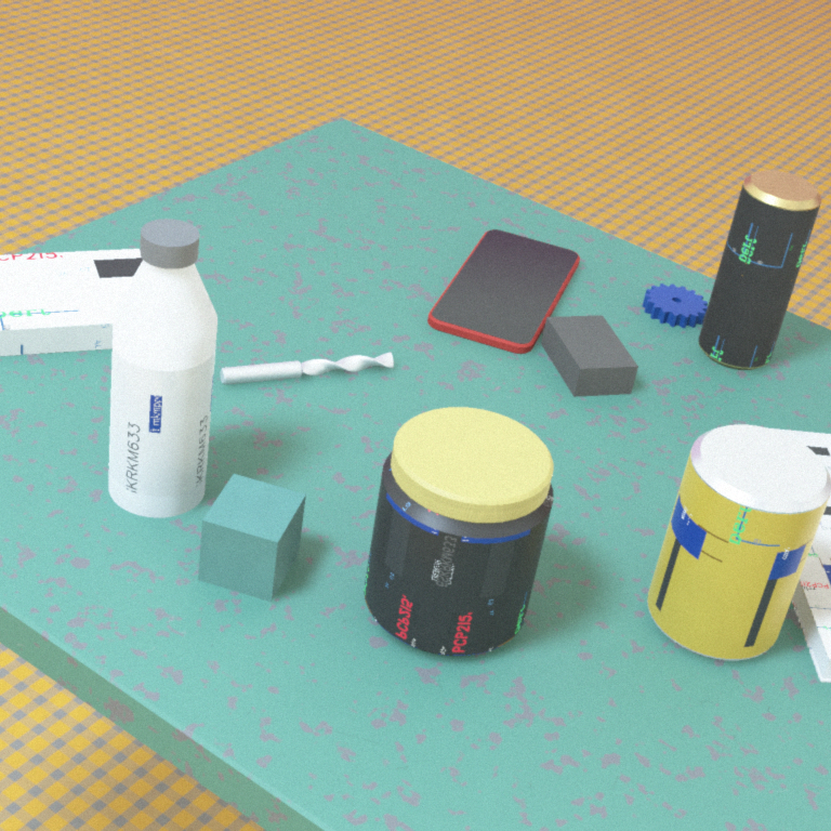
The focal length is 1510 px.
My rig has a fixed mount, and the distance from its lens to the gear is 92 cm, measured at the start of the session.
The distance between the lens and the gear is 92 cm.
